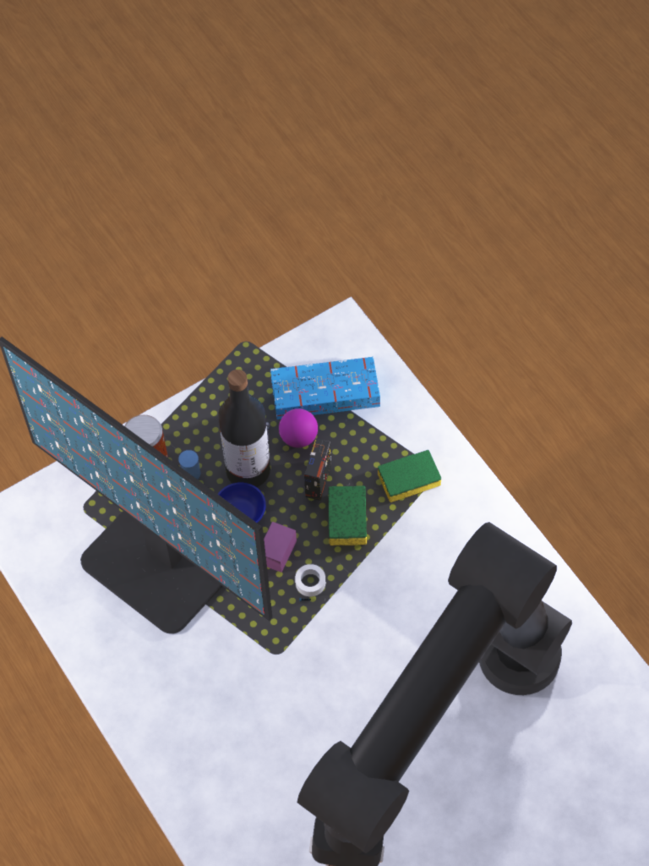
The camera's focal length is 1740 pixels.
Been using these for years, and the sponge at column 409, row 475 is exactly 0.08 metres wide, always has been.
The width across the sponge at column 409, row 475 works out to 0.08 metres.
